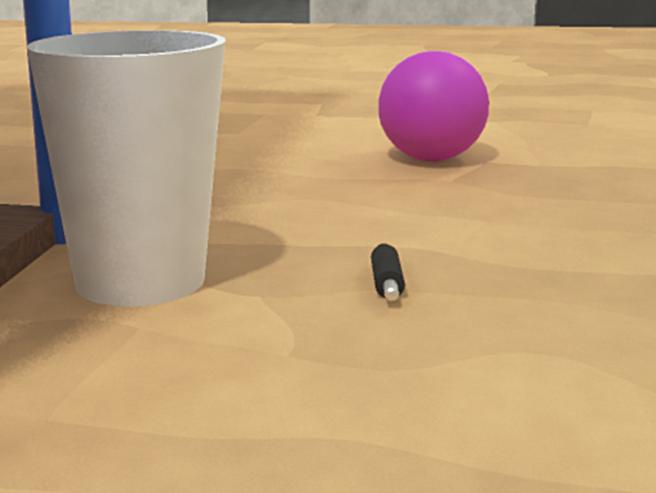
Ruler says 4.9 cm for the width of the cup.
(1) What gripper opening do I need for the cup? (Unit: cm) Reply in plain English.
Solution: That's given as 4.9 centimetres.
